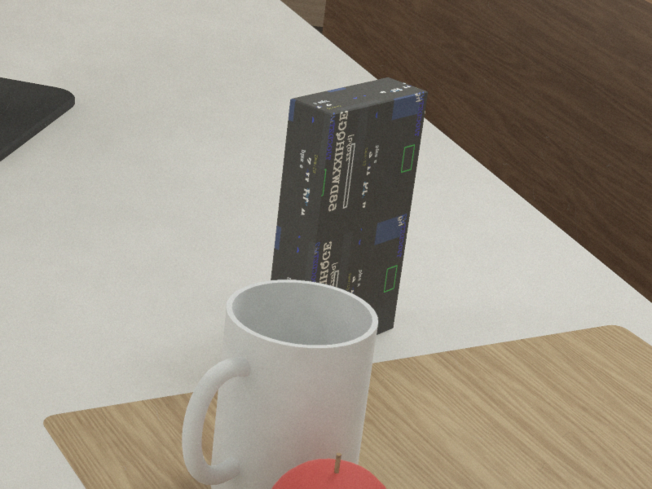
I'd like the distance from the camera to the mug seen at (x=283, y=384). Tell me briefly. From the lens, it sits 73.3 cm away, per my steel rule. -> 73.3 cm from the camera.
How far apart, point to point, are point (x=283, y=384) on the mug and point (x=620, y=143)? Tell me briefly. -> Straight line: 88.6 cm.
